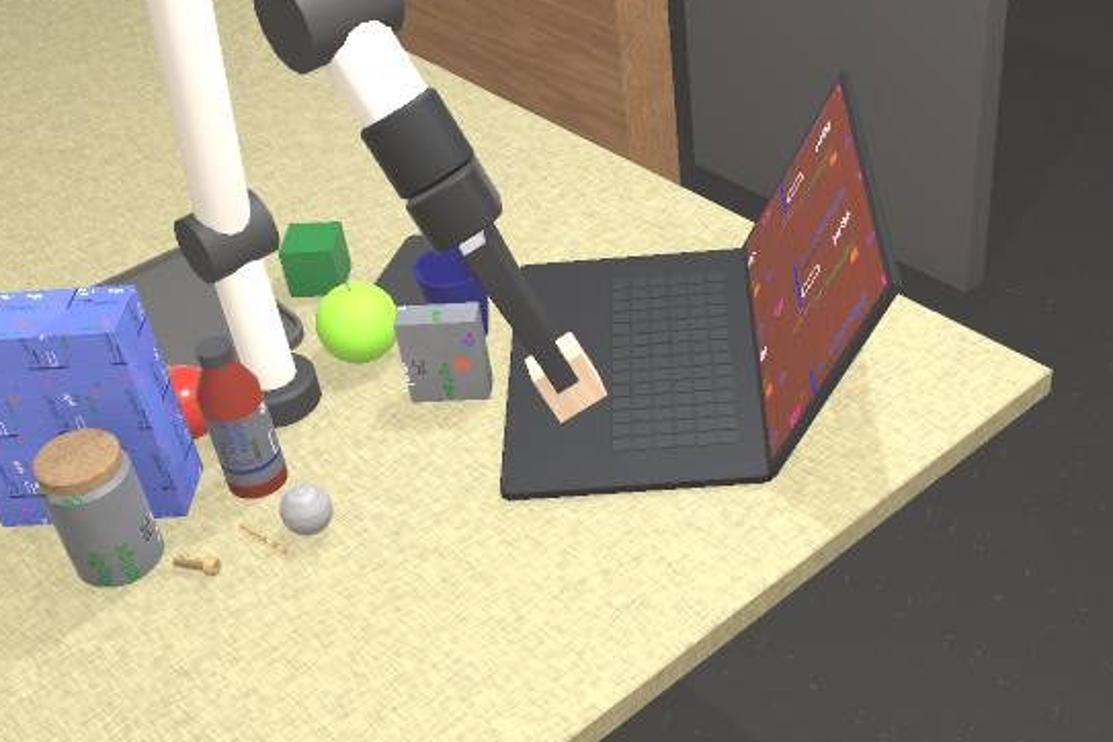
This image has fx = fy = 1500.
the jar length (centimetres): 13
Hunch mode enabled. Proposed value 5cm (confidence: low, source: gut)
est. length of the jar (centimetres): 13
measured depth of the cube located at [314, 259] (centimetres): 152
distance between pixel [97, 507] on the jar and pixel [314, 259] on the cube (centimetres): 42
